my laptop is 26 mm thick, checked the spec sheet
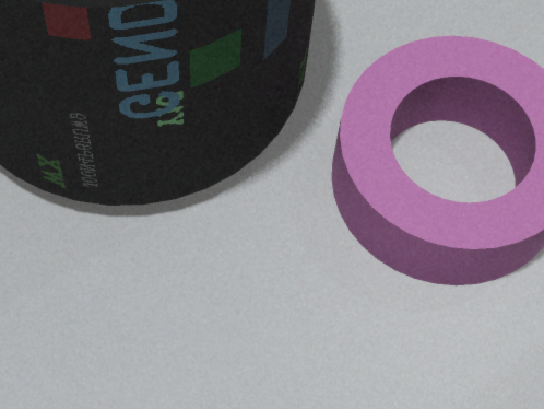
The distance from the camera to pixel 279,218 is 274 mm.
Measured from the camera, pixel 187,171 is 259 mm away.
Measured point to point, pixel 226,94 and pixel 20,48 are 44 mm apart.
